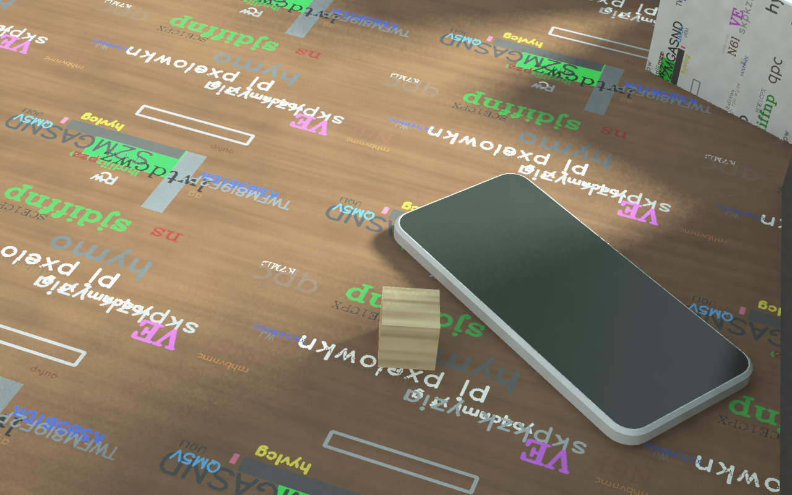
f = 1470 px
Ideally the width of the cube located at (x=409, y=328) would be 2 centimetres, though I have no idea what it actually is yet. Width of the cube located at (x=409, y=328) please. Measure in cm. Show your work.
Distance from the camera ≈ 54.3 cm
Opposite edges: (379, 326), (439, 330)
Size in pixels = √((439 - 379)² + (330 - 326)²) = 60 px
Real size = distance from the camera · size in pixels / focal length = 54.3 · 60 / 1470 = 2.2 cm
